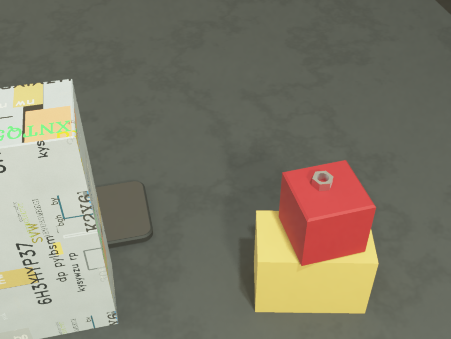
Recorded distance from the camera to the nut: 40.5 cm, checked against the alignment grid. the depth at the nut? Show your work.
Distance from the camera = 40.5 cm (your figure)
So the depth is 40.5 cm.
